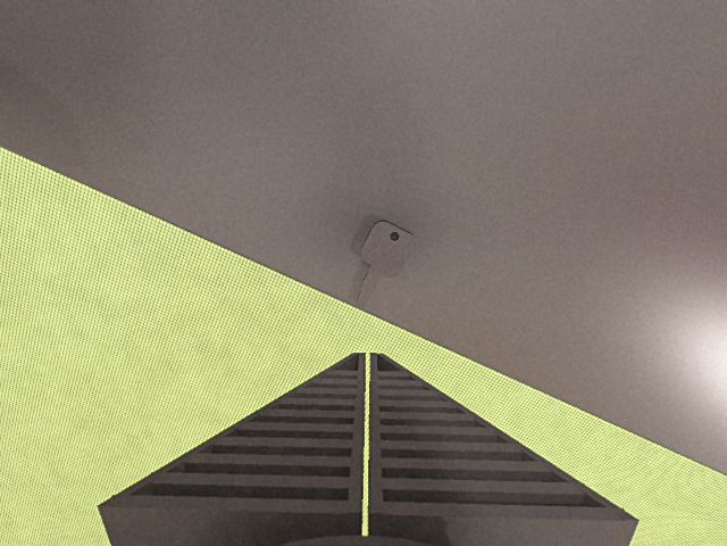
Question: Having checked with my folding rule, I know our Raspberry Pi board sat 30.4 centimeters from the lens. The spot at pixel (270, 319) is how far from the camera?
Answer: around 97.8 centimeters

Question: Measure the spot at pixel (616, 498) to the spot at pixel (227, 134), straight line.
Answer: around 143.8 centimeters

